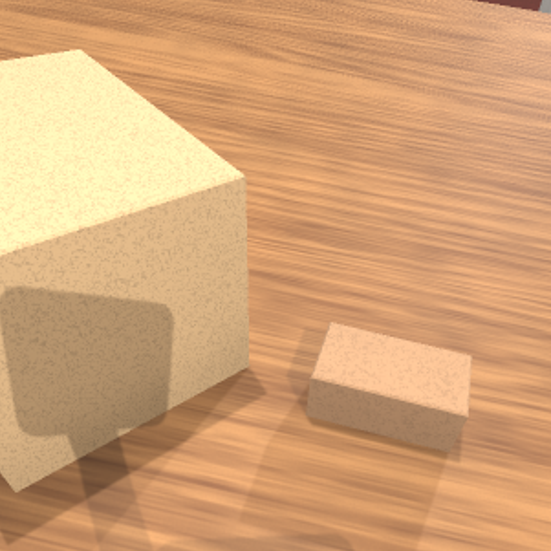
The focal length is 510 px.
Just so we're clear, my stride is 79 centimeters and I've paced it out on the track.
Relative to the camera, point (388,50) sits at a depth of 57 centimeters.
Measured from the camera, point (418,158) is 39 centimeters away.
